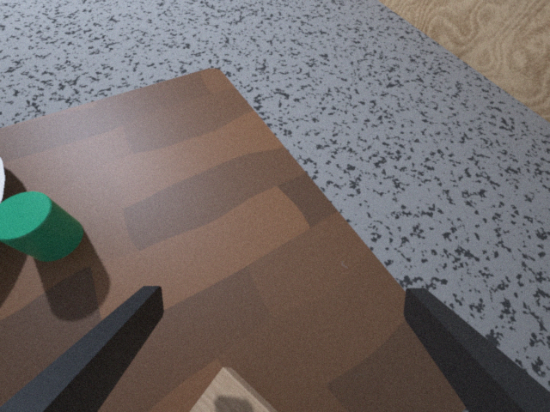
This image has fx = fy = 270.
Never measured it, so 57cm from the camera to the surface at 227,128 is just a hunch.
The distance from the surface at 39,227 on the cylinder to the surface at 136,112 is 16.1cm.
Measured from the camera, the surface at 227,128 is 27.7cm away.
